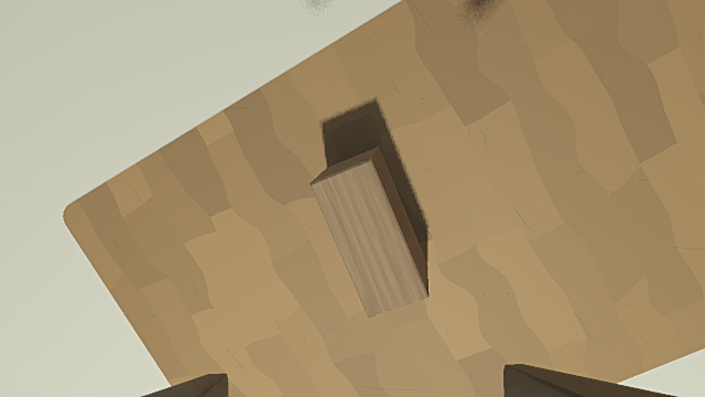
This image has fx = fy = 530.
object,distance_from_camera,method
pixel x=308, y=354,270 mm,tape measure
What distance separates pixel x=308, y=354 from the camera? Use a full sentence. Relative to the camera, pixel x=308, y=354 sits at a depth of 270 mm.
